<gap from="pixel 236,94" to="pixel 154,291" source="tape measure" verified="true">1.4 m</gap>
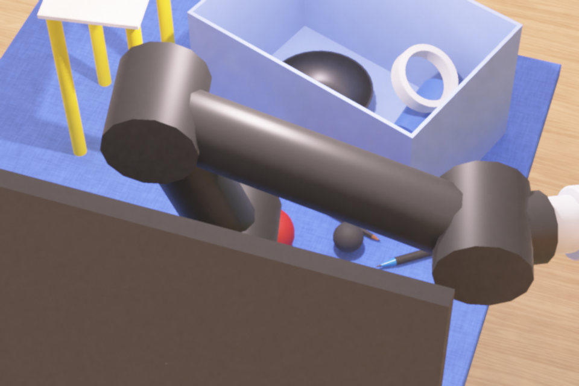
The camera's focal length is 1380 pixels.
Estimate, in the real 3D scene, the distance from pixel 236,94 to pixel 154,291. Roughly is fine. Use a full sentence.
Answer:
Taking depth into account, pixel 236,94 and pixel 154,291 are 1.4 m apart.
